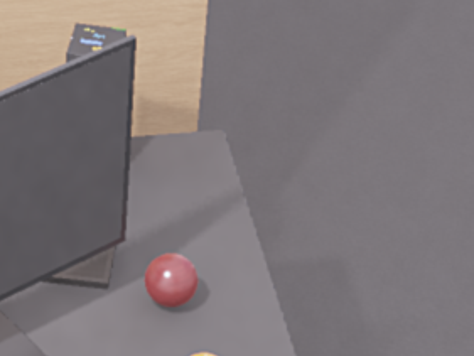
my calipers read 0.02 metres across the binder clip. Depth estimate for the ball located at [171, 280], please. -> 2.85 metres.
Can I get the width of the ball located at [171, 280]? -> 0.07 metres.
